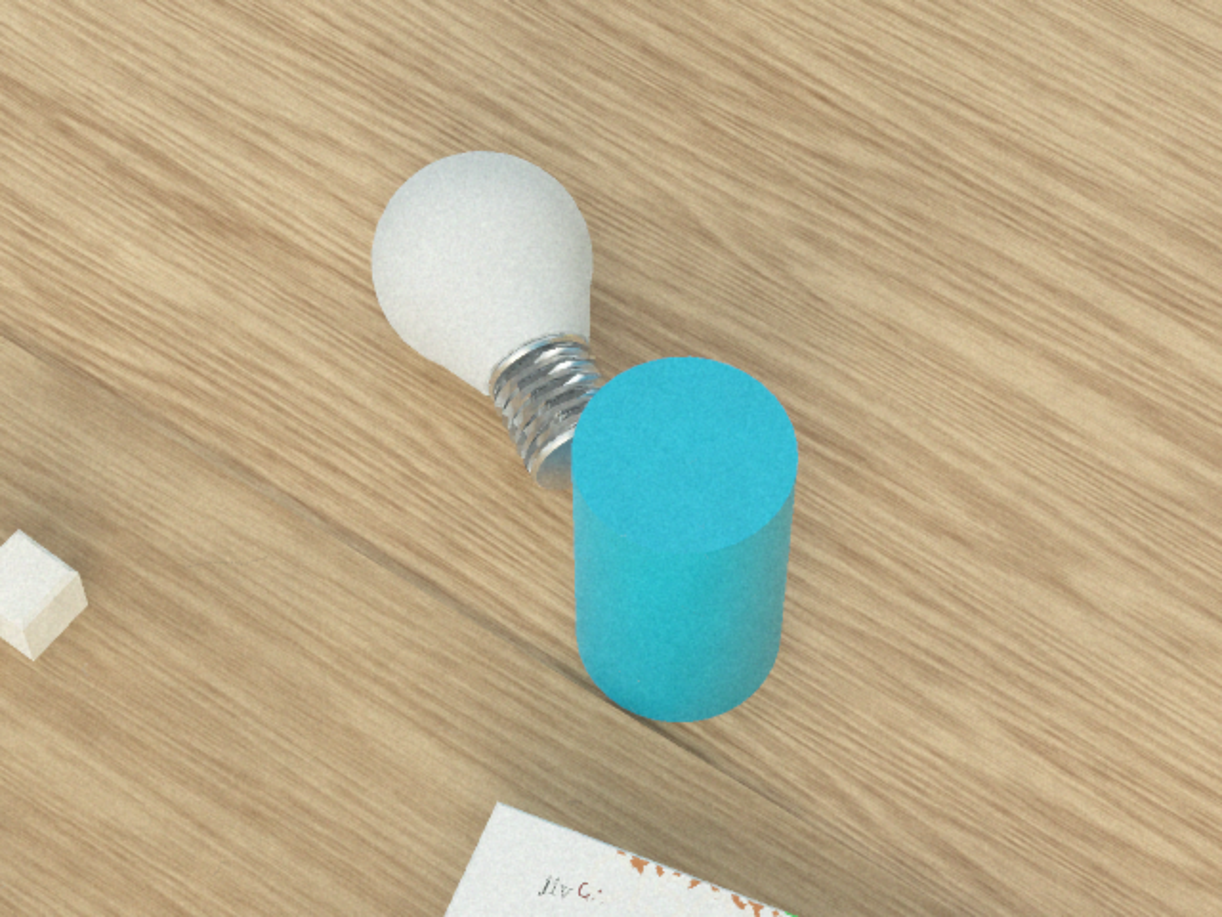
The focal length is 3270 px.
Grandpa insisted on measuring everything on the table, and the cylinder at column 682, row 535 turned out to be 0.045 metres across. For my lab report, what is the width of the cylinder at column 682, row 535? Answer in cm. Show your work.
True span = 4.5 cm, as given
No estimate is needed, so the answer is 4.5 cm.
